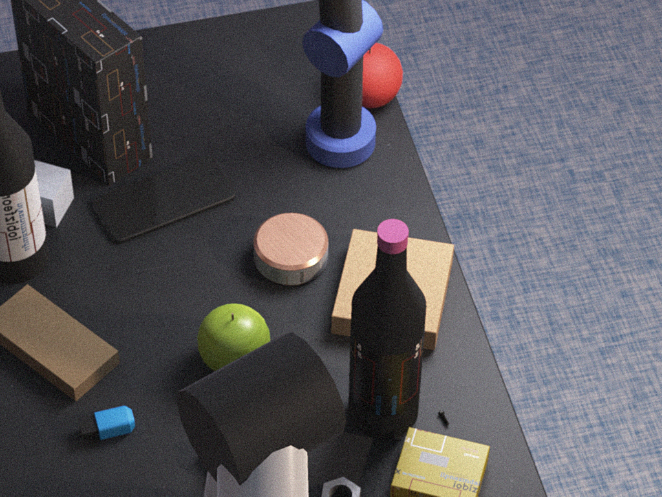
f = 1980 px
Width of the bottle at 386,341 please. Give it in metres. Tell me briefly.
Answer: Just about 0.07 meters.
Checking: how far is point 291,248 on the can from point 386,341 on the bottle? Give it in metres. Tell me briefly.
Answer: About 0.29 meters apart.
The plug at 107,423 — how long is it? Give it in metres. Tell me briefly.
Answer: 0.06 meters or so.
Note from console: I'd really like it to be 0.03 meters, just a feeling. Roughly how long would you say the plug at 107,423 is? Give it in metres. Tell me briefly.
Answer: Looks like 0.06 meters.
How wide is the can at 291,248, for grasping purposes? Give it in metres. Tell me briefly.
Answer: Something like 0.08 meters.
